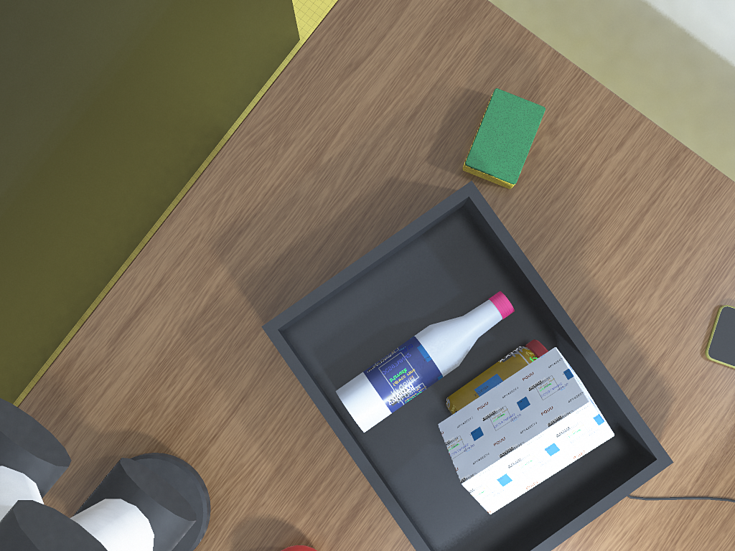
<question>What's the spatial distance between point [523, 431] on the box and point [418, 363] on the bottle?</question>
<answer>16.5 centimeters</answer>
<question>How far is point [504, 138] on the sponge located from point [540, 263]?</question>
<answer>16.2 centimeters</answer>
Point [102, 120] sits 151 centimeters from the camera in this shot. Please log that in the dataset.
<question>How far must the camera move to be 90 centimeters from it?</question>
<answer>61 centimeters</answer>
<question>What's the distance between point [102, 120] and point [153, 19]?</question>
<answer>18.3 centimeters</answer>
